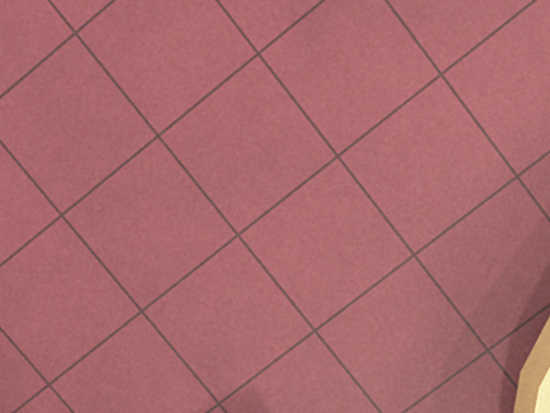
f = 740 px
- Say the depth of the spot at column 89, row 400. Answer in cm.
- About 19.8 centimeters.
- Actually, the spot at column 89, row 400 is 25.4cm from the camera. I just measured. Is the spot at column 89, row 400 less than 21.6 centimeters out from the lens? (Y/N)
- N.
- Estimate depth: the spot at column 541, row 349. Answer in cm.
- About 25.1 centimeters.
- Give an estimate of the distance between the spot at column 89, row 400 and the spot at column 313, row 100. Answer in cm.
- About 12.9 centimeters.
